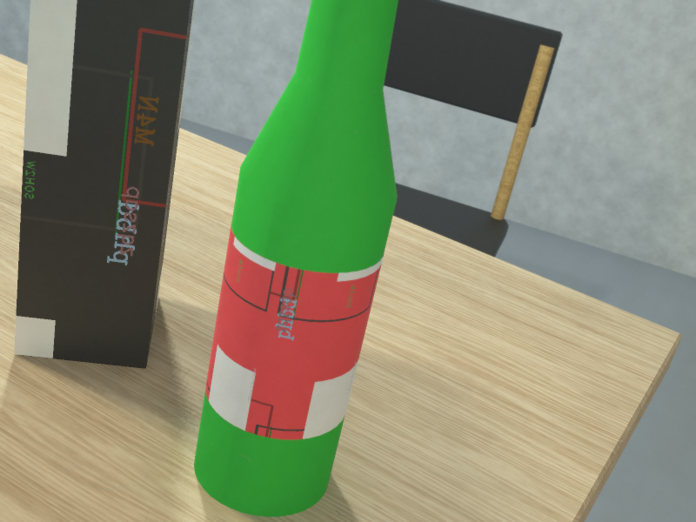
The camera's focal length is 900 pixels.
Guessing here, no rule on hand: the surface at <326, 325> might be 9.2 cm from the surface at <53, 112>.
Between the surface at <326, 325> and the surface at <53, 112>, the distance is 15.5 cm.
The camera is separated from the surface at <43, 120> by 38.7 cm.
